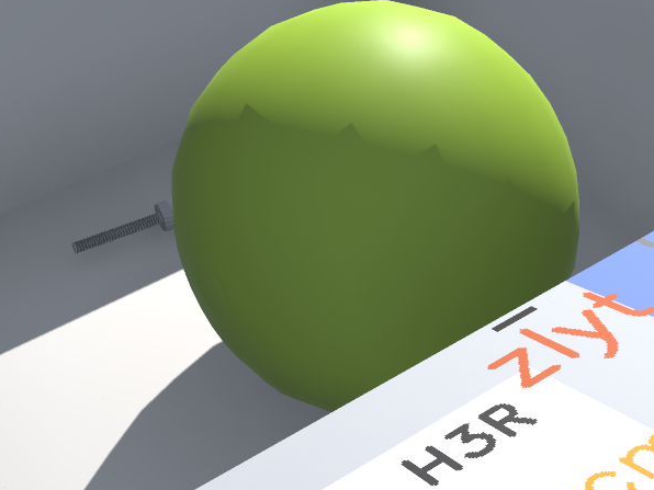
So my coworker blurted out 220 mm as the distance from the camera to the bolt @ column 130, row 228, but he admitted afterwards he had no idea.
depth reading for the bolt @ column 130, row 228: 283 mm
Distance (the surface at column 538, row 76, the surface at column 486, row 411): 168 mm
